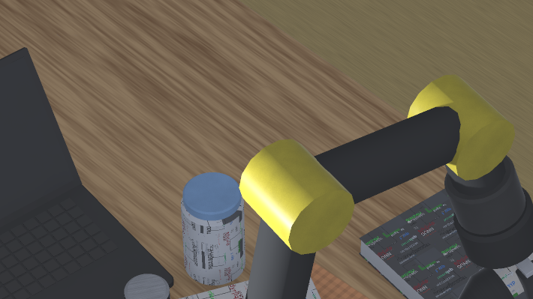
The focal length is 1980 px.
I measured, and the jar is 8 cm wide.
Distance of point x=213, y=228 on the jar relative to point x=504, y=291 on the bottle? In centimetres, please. 49
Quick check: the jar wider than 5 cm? Yes.
